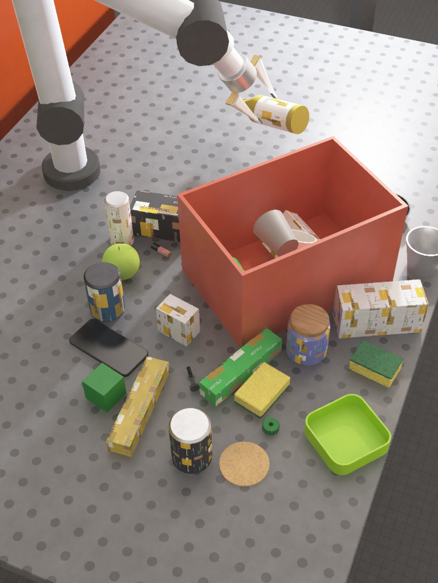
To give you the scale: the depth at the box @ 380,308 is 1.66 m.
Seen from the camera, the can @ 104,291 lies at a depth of 1.69 m.
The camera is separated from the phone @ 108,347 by 1.7 m.
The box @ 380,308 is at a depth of 1.66 m.
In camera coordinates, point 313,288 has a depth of 1.69 m.
